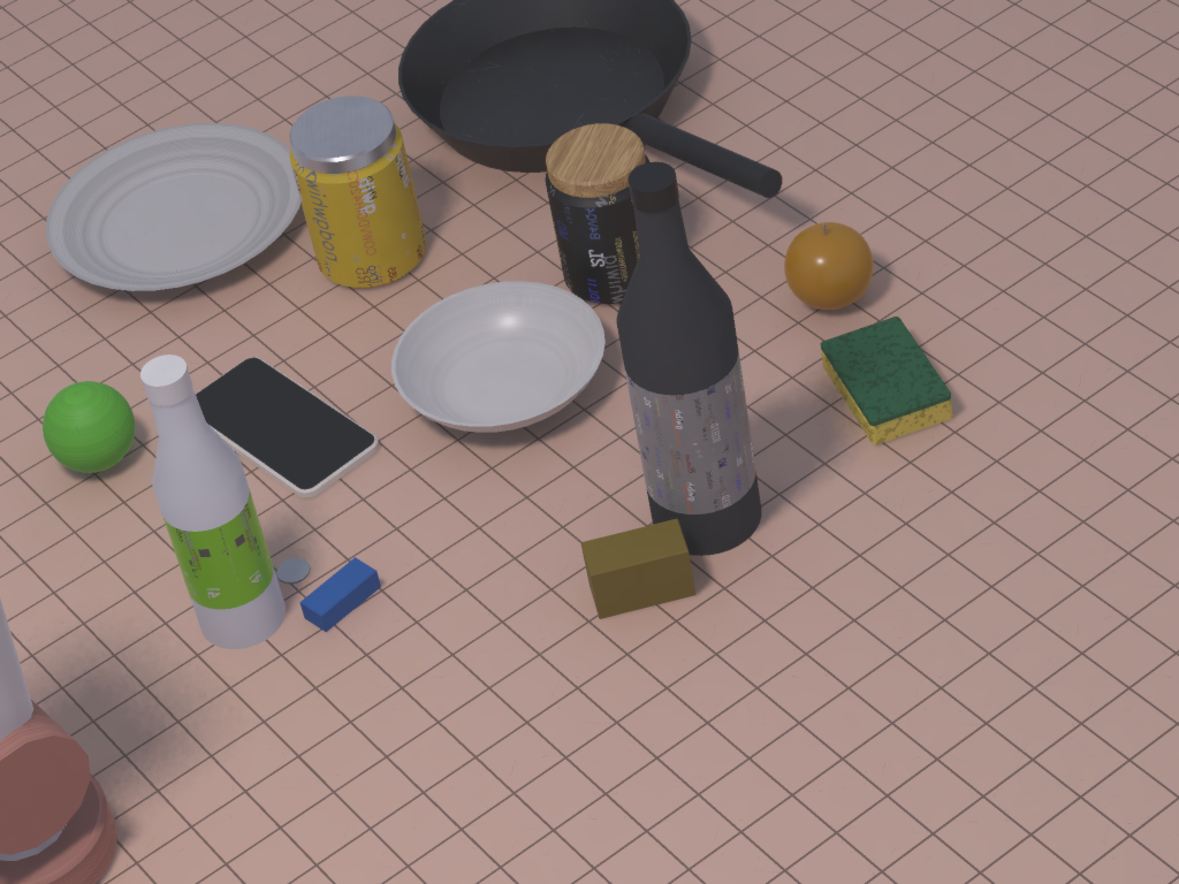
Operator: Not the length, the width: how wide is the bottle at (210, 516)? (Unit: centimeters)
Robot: 6
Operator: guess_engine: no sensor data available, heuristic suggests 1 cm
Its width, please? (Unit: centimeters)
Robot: 6
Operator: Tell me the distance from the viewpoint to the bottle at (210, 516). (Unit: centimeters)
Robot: 195
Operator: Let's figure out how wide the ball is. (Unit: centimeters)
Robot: 6
